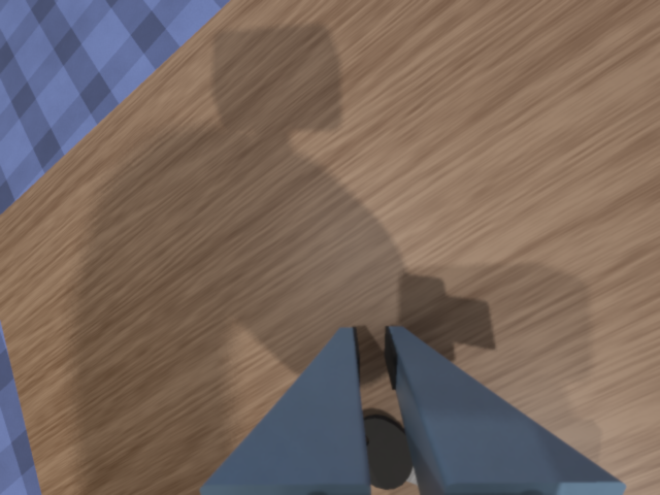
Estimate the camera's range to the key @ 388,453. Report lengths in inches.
3.5
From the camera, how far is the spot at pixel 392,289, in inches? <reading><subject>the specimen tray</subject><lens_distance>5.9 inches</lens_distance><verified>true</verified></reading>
3.8
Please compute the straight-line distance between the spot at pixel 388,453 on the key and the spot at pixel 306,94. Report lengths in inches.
5.4
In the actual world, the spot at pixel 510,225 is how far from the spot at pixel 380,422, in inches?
3.1
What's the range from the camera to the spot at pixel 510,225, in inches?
3.5
